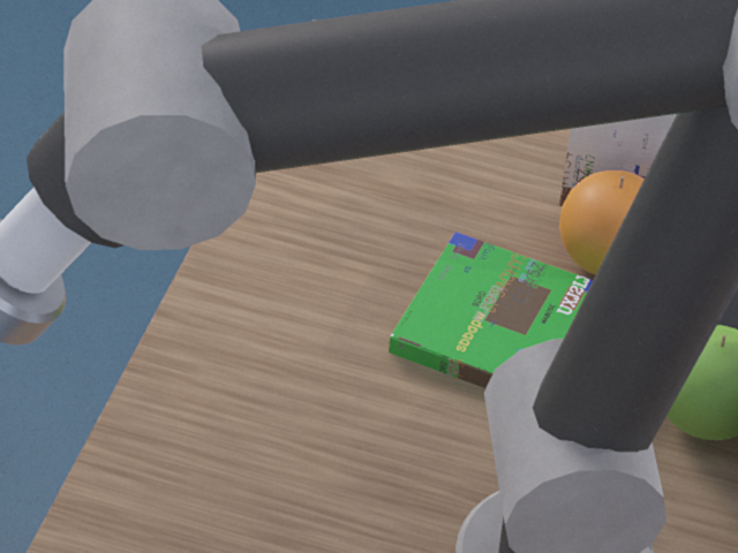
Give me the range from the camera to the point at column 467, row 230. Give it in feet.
7ft
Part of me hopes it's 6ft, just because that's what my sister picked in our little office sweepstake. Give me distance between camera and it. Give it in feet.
7ft
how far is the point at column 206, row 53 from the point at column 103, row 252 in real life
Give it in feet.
6ft
